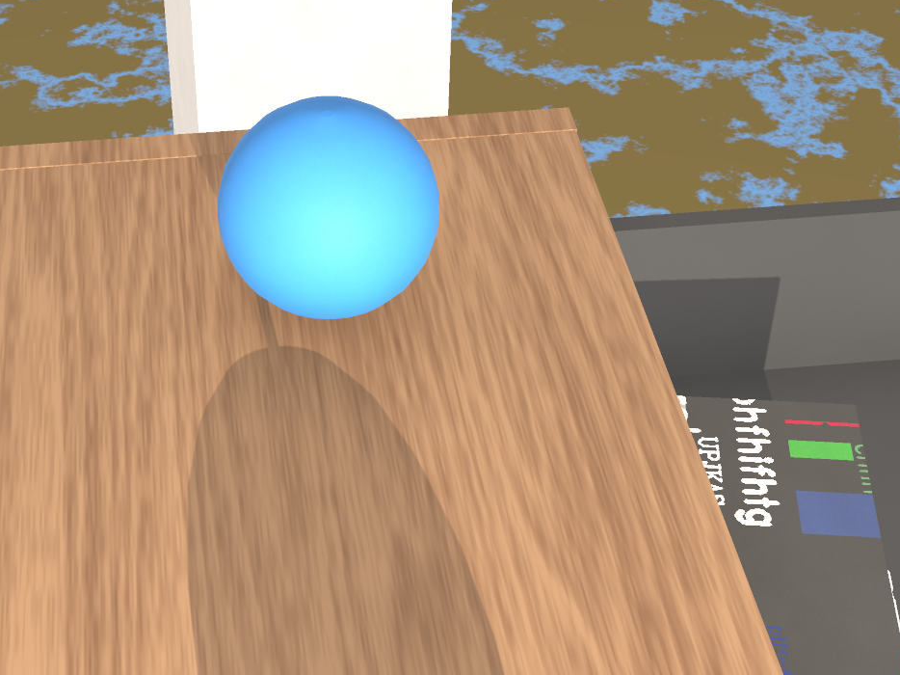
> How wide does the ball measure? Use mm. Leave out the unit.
65
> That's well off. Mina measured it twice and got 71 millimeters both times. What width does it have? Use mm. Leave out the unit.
71
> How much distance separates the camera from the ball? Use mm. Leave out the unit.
572
